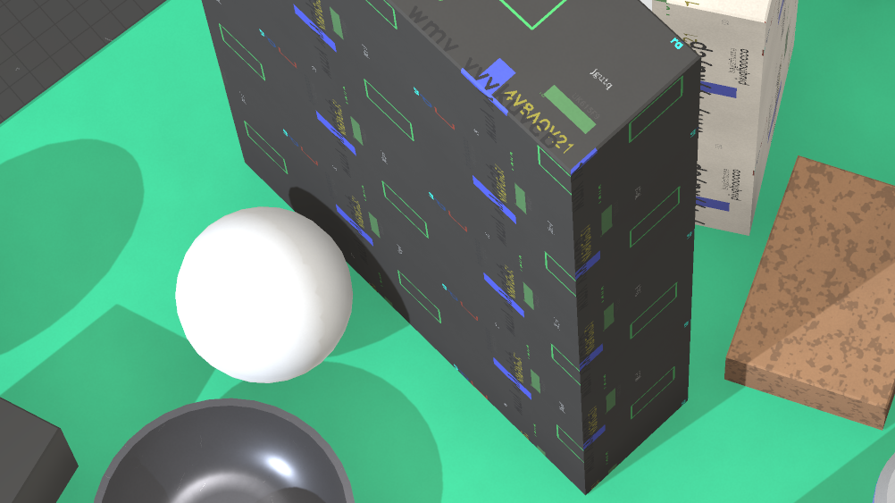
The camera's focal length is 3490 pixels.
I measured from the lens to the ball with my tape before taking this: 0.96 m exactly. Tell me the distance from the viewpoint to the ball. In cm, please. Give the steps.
Depth = 96.0 cm, as given
Answer: 96.0 cm
